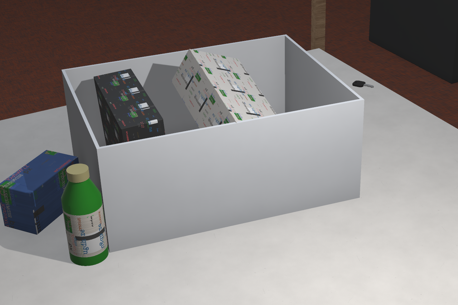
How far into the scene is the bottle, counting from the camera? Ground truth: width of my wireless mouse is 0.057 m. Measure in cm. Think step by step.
Physical size ≈ 5.4 cm
Edge pixels: (63, 217), (103, 212)
Size in pixels = sqrt((103 - 63)^2 + (217 - 212)^2) = 40 px
Focal length ≈ 830 px
Distance from the camera = focal length * physical size / size in pixels = 830 * 5.4 / 40 = 112.0 cm
